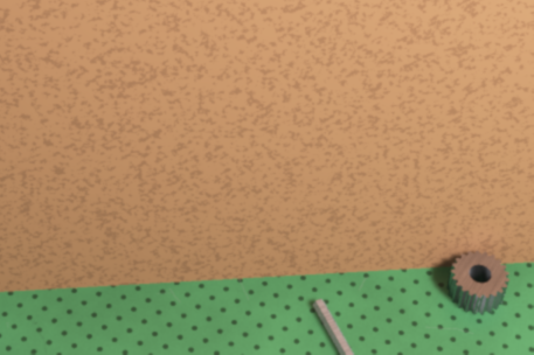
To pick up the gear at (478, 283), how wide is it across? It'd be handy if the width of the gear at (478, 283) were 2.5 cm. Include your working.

Depth ≈ 62.3 cm
Opposite edges: (450, 275), (505, 290)
Apparent span = √((505 − 450)² + (290 − 275)²) = 57 px
Focal length ≈ 1400 px
True span = depth × apparent span ÷ focal length = 62.3 × 57 ÷ 1400 = 2.5 cm
